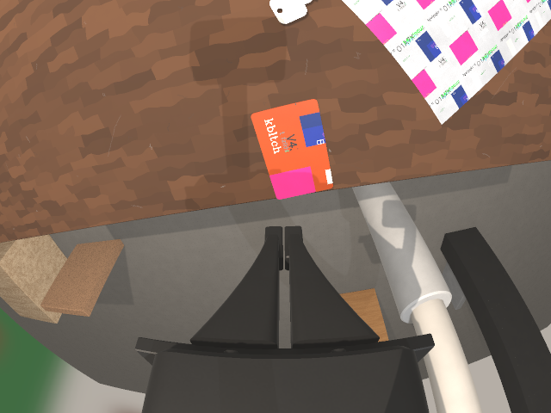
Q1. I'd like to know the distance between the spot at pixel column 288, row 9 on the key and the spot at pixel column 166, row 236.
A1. Approx. 132.4 cm

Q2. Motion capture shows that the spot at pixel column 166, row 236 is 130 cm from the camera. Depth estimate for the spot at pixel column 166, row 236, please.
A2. 130 cm

